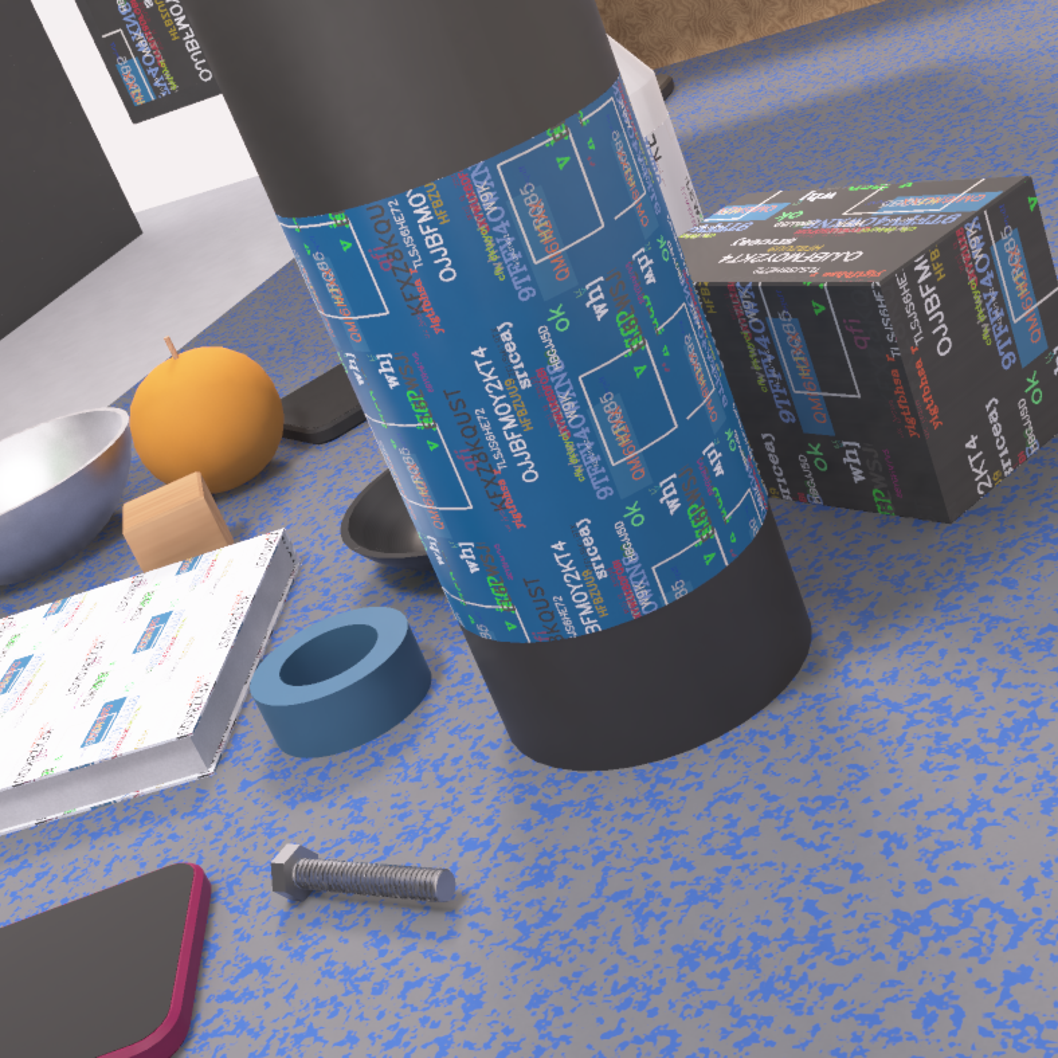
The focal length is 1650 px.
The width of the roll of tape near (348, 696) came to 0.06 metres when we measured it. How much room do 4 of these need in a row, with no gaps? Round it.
0.24 metres
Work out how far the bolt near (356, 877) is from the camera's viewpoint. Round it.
0.49 metres
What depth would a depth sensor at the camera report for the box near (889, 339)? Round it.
0.54 metres
